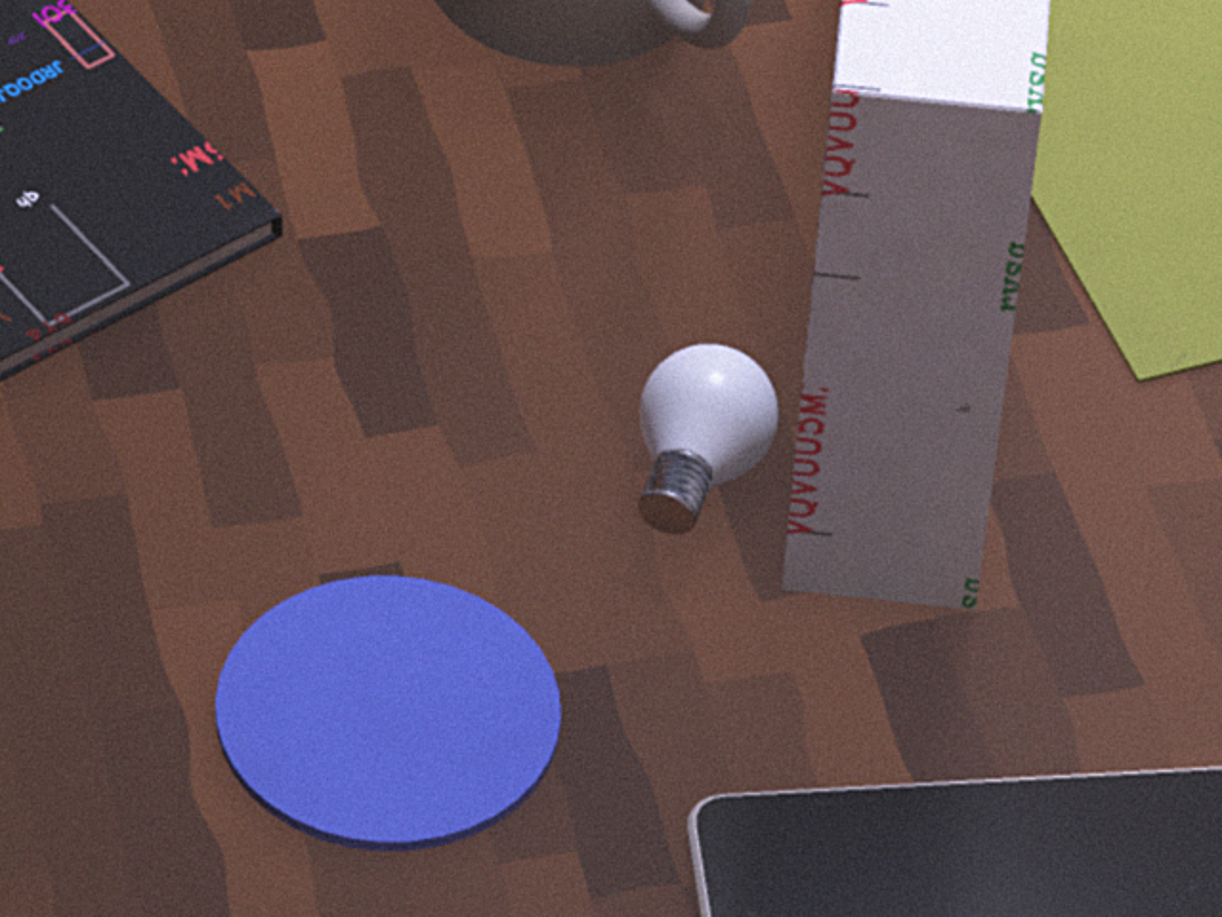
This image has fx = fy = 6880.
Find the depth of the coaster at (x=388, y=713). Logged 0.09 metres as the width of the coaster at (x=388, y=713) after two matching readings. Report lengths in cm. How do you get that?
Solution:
Physical span ~ 9.0 cm, as given
Edge pixels: (216, 714), (560, 714)
Apparent span = 560 - 216 = 344 px
Distance from the camera = focal length * physical span / apparent span = 6880 * 9.0 / 344 = 180.0 cm
